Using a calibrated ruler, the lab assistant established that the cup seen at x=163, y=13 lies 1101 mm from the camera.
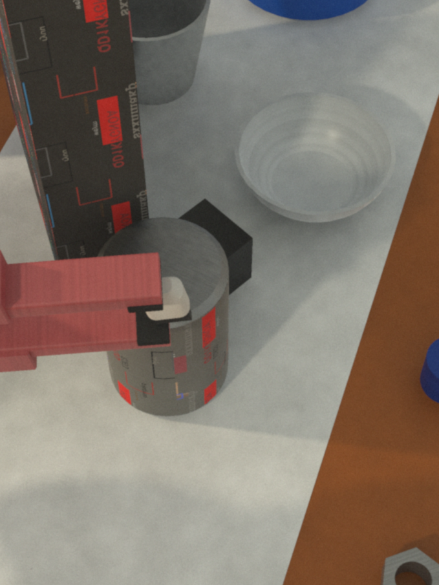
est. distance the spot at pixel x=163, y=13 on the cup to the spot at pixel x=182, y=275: 401 mm
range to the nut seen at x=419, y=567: 818 mm
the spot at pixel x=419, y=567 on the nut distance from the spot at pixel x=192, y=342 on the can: 236 mm
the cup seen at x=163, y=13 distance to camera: 1101 mm
